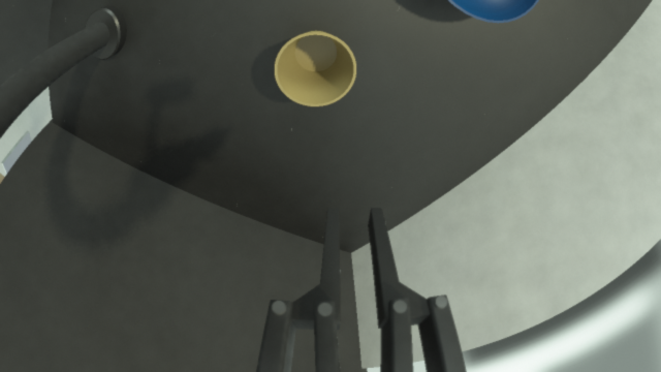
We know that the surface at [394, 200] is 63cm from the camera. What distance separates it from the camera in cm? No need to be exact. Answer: 63cm
